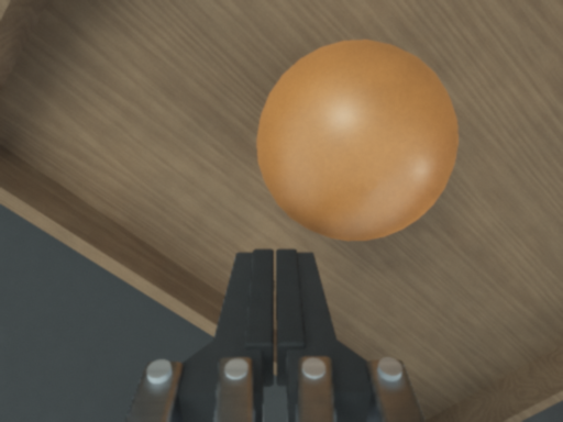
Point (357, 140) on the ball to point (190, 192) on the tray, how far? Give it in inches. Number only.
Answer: 3.4
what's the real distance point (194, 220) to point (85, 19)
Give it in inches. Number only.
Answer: 3.1
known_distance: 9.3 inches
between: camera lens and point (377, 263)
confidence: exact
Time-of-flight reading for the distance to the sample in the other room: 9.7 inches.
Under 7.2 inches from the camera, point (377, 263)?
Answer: no
